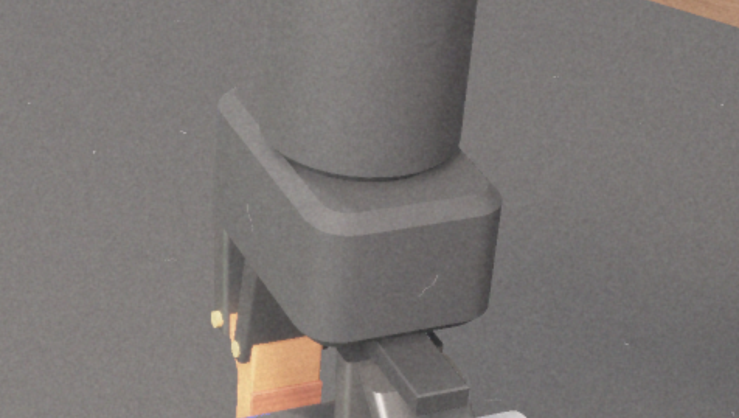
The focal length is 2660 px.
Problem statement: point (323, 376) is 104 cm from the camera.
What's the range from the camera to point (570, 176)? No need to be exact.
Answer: 118 cm
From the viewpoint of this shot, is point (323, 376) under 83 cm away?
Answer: no
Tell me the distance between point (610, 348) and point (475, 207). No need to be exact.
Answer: 43 cm
